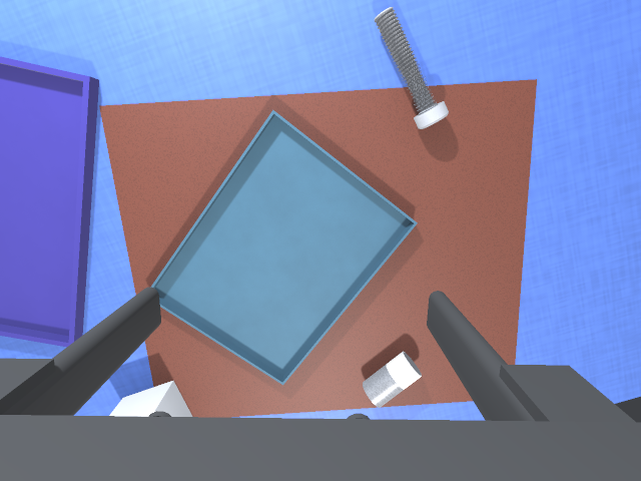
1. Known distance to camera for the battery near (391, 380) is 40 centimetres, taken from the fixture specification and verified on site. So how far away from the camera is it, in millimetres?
It's 400 millimeters, as stated.
